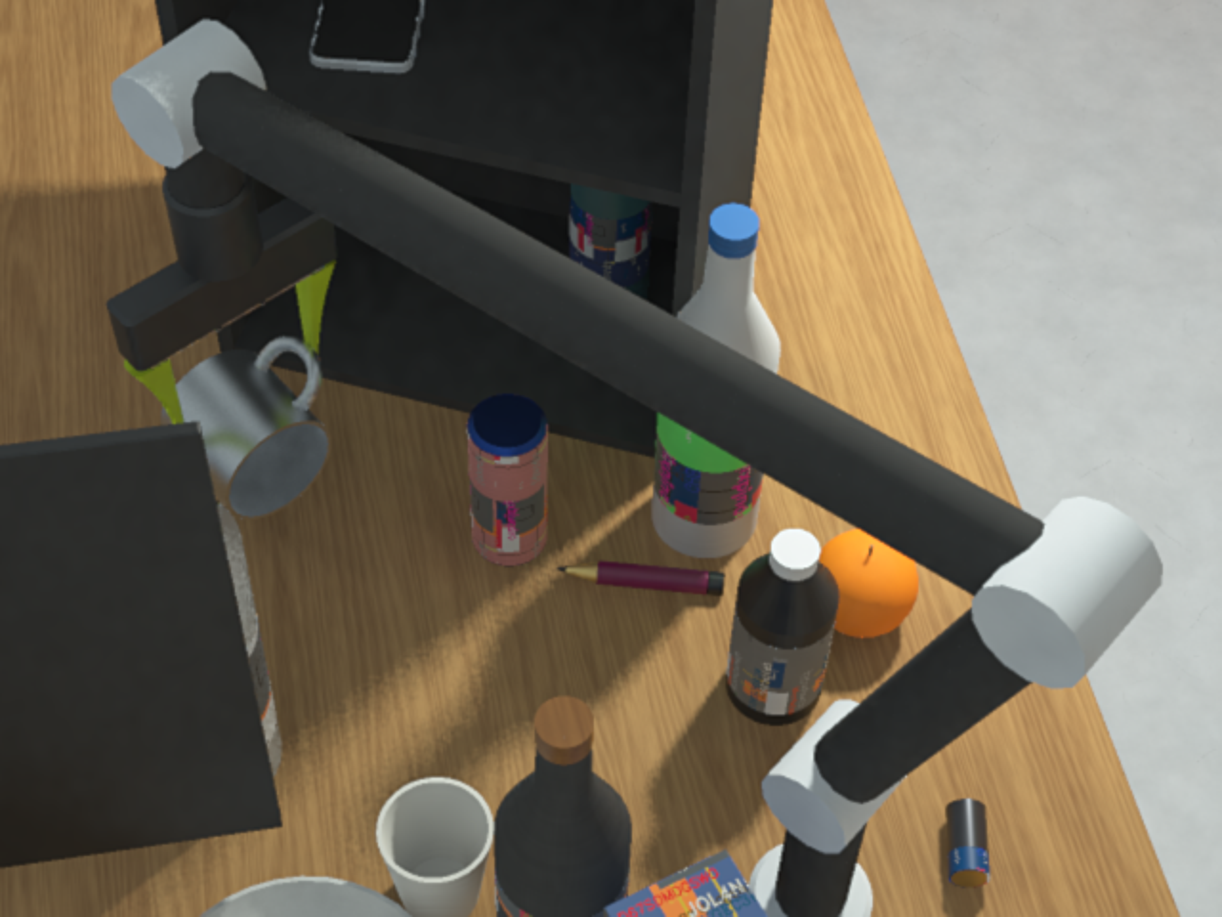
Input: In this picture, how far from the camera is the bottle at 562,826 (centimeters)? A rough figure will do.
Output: about 111 cm
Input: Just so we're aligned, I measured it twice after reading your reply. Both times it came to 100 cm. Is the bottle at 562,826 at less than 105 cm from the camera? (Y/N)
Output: Y
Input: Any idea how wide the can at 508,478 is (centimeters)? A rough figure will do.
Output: about 5 cm
